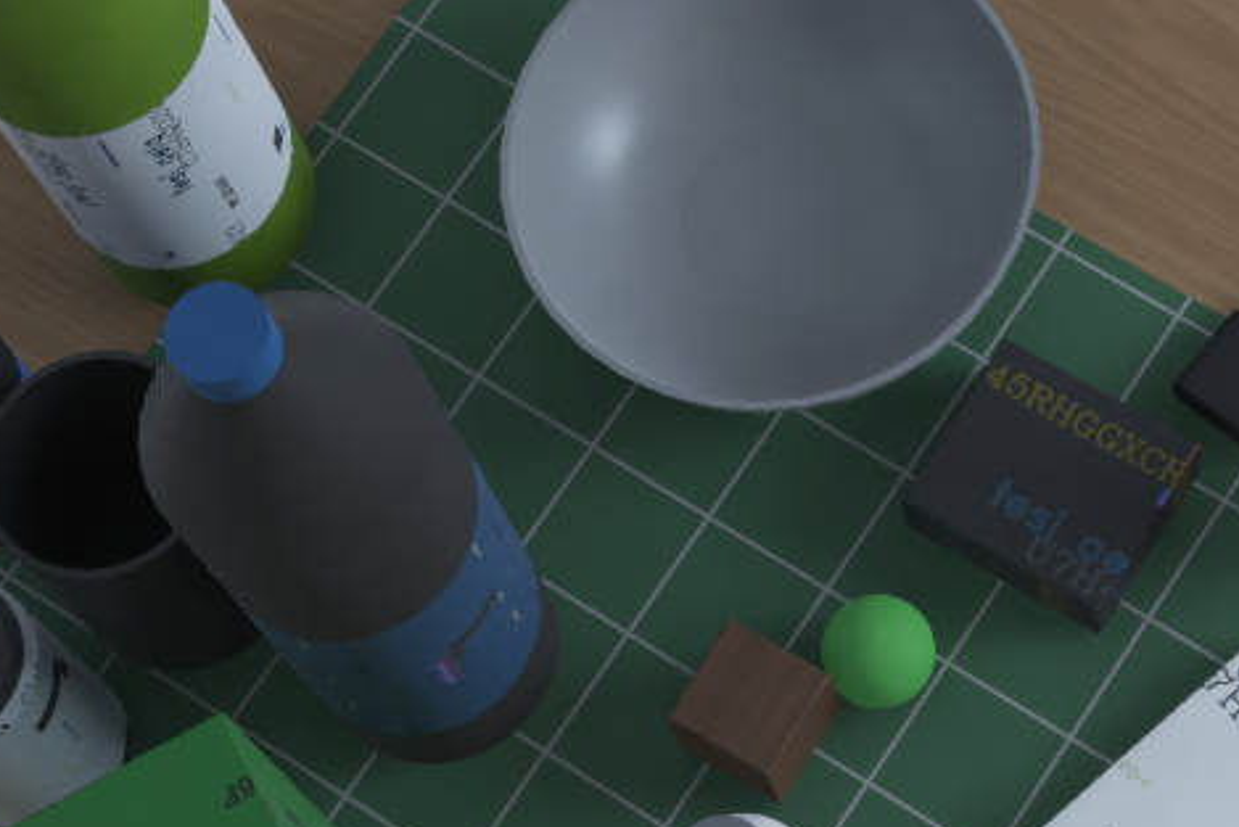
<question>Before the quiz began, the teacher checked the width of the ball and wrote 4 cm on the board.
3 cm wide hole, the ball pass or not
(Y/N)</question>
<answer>N</answer>
